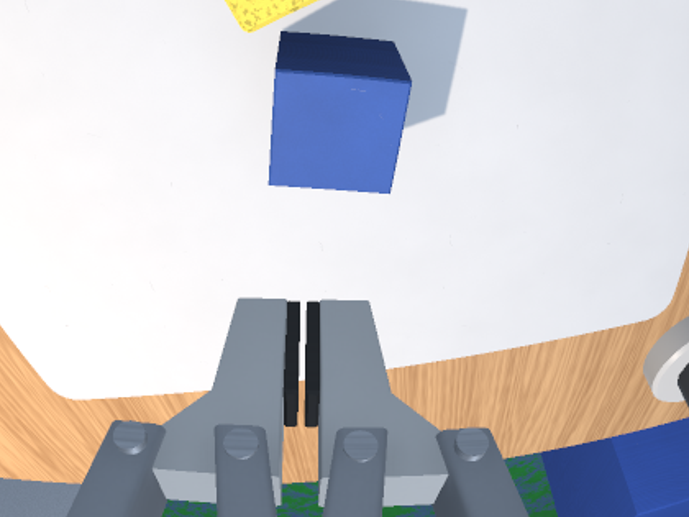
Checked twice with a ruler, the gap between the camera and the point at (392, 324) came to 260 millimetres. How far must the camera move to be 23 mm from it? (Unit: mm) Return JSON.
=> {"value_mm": 237}
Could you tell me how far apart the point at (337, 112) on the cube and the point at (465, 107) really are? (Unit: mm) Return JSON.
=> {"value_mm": 63}
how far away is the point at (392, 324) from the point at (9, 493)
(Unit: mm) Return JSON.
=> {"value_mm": 1131}
